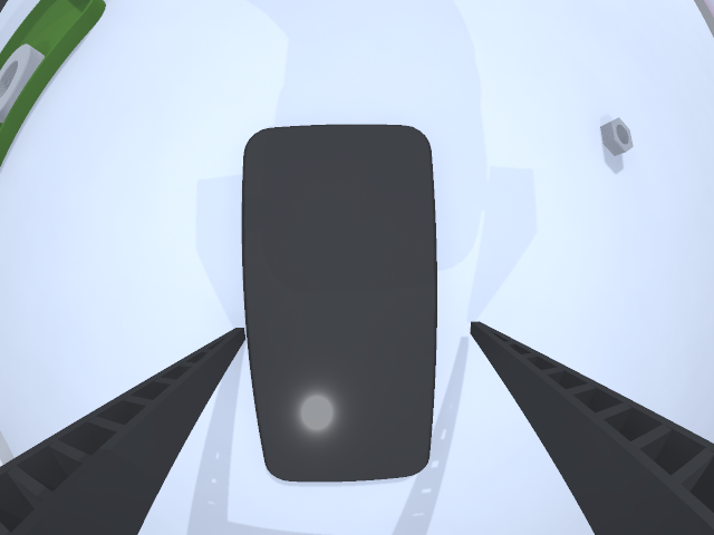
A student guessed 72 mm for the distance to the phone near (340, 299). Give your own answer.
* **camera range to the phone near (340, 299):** 114 mm
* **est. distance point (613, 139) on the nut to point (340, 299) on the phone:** 171 mm
